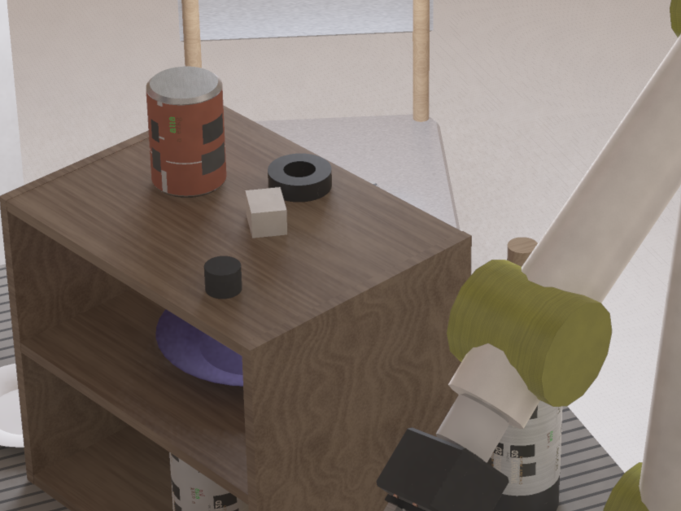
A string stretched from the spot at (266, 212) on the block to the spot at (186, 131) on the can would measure 12 cm.
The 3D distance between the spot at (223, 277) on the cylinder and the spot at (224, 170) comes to 21 cm.
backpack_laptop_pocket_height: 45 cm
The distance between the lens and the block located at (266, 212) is 242 cm.
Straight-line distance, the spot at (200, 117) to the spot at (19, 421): 50 cm.
